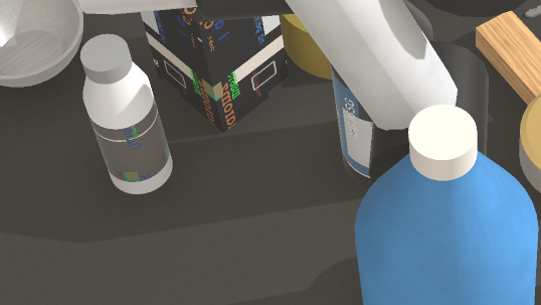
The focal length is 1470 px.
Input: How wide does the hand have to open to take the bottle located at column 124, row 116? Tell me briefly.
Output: Maybe 0.043 m.
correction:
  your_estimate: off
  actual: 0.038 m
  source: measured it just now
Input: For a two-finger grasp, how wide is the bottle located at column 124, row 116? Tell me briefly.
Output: 0.038 m wide.
